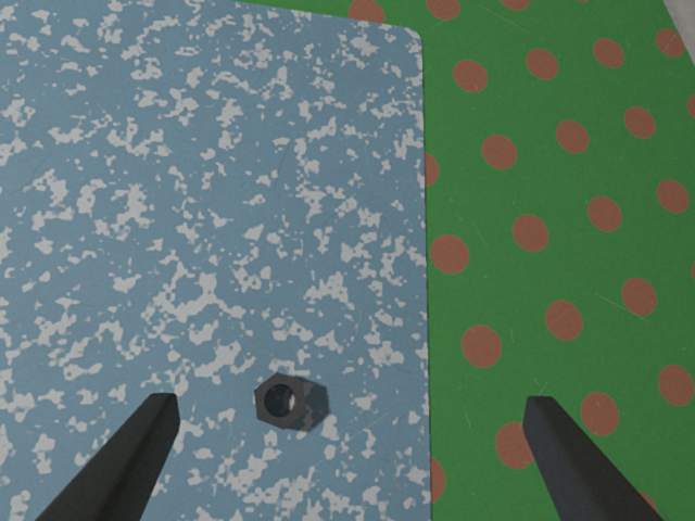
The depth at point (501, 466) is 29 cm.
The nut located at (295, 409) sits 27 cm from the camera.
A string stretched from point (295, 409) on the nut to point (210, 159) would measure 16 cm.
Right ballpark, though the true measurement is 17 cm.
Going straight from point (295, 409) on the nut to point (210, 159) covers 17 cm.
